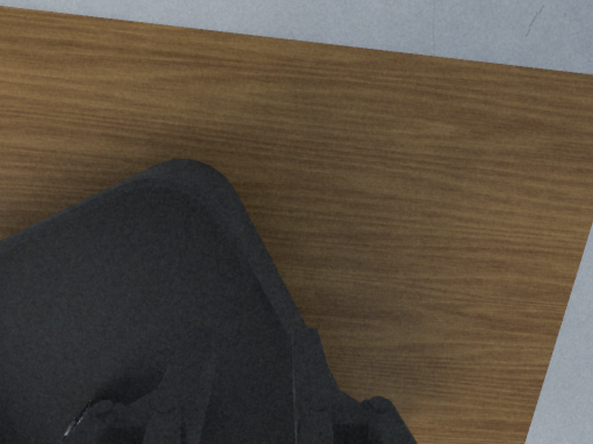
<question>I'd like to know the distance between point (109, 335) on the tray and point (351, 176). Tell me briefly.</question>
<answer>Just about 13.3 centimetres.</answer>
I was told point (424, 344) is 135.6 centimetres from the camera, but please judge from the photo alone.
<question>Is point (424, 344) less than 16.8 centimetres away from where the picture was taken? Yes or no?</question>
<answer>No.</answer>
